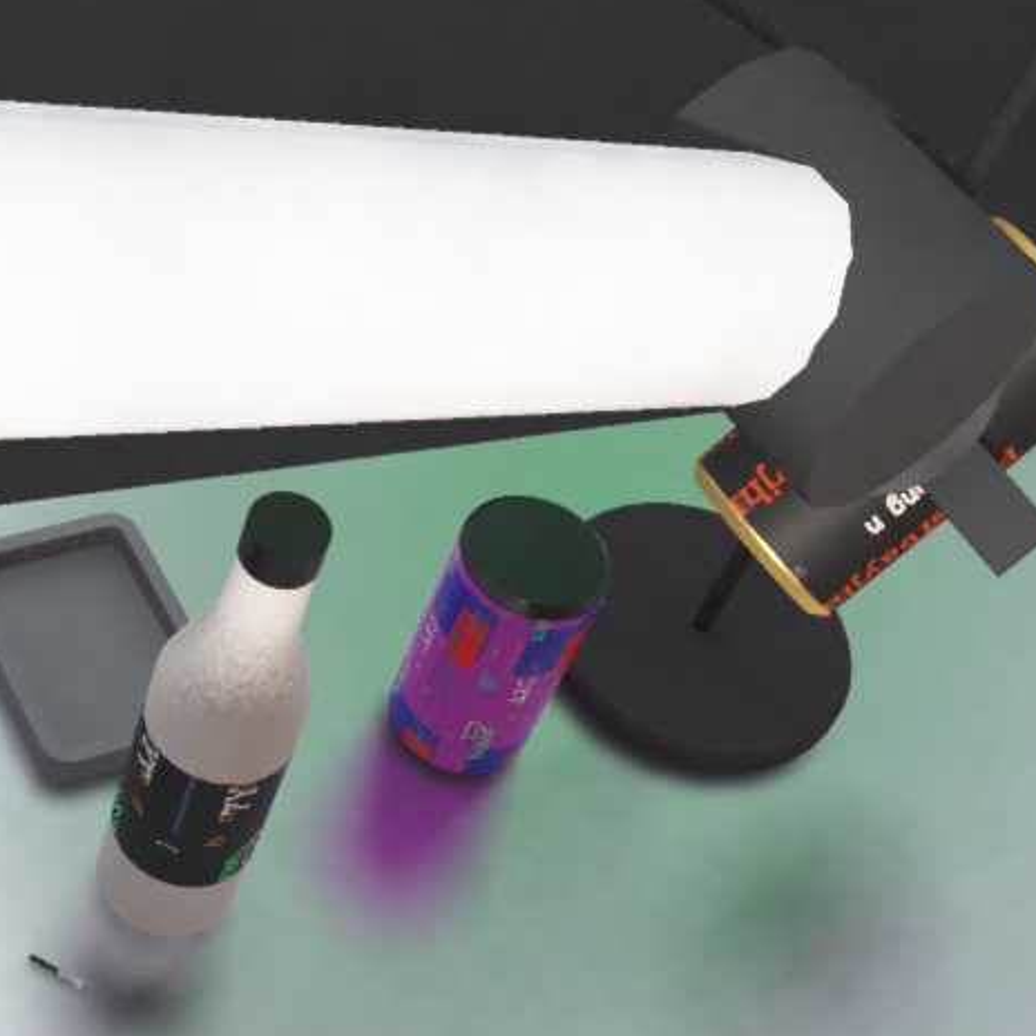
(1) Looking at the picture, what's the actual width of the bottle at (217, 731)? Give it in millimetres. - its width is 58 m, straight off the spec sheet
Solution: That 58 m doesn't fit this picture. I'd estimate 58 mm.
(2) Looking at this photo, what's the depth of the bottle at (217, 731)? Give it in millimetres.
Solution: 869 mm
